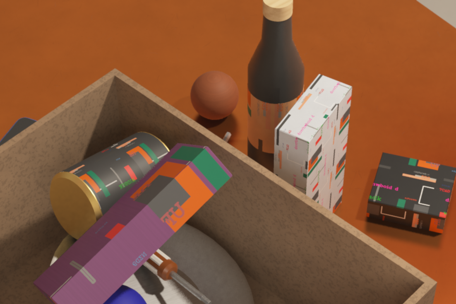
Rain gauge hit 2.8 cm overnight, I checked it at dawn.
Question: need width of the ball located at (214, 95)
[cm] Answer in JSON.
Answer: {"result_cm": 5.5}

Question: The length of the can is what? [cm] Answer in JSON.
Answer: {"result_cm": 12}

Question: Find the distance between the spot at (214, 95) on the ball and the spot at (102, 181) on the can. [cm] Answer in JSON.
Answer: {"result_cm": 28.1}

